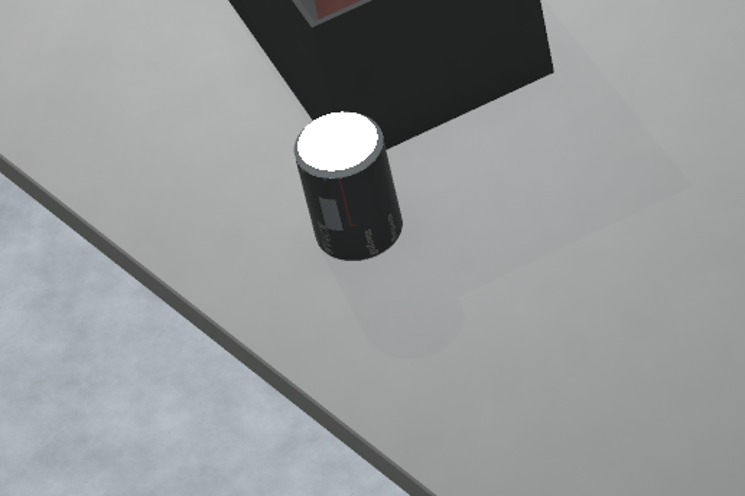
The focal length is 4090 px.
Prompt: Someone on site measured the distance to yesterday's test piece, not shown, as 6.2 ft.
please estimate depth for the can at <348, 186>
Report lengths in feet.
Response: 10.9 ft.

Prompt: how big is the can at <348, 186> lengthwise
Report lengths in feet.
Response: 0.4 ft.

